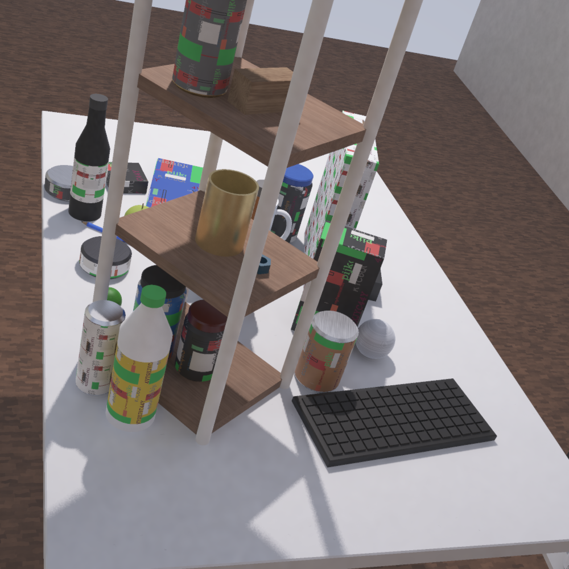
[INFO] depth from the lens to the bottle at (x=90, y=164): 53.5 inches
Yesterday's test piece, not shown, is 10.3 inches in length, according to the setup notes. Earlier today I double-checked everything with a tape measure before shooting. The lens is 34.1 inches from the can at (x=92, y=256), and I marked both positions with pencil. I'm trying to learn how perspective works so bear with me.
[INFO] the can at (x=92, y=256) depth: 34.1 inches
